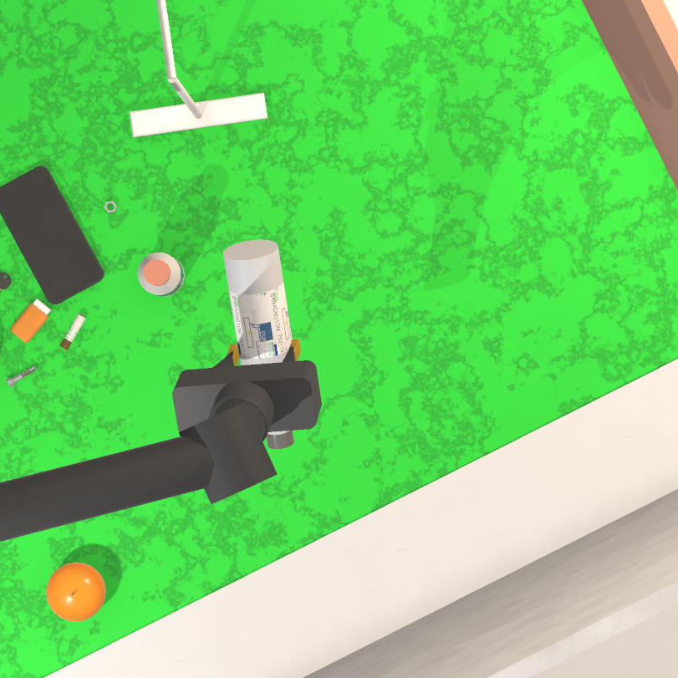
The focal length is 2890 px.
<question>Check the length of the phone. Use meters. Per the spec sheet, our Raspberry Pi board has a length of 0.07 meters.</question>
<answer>0.15 meters.</answer>
